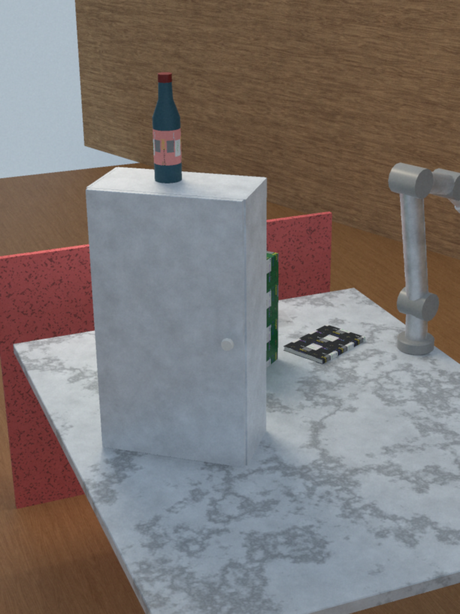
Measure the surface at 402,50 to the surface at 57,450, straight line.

about 3.08 metres

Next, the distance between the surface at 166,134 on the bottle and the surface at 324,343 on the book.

about 0.97 metres

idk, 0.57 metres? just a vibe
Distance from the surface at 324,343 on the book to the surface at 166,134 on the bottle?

about 0.97 metres

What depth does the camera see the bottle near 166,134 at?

about 2.28 metres

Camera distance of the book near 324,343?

about 3.02 metres

